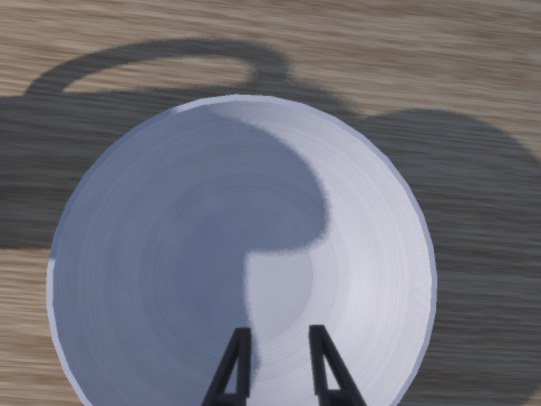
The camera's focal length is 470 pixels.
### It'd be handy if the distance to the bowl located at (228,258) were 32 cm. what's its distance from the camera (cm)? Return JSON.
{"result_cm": 28}

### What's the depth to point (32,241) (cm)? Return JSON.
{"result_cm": 27.8}

